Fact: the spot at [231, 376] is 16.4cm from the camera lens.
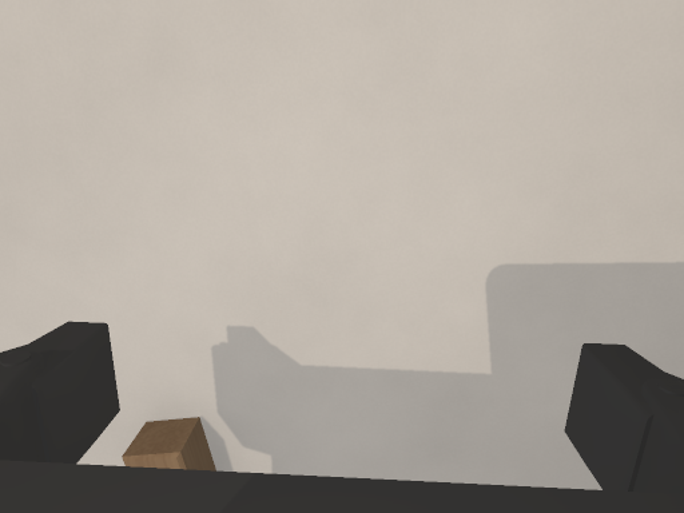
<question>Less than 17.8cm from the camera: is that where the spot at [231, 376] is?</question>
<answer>Yep.</answer>
